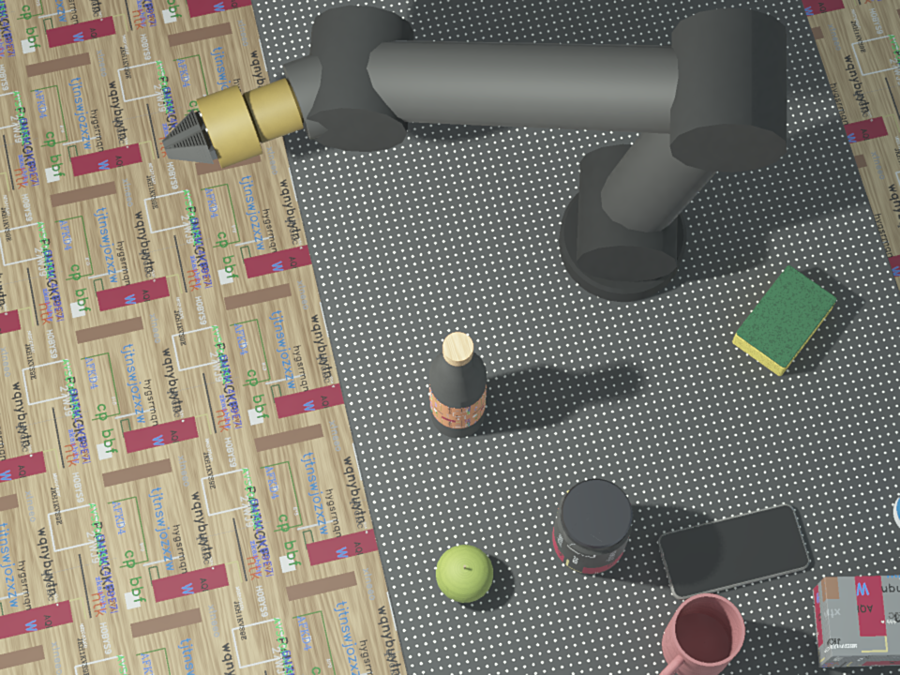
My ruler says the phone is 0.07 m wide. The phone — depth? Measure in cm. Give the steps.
Physical size = 7.0 cm (your figure)
Edge pixels: (725, 519), (742, 584)
Apparent size = √((742 − 725)² + (584 − 519)²) = 67 px
Focal length ≈ 1910 px
Depth = focal length × physical size / apparent size = 1910 × 7.0 / 67 = 199.6 cm
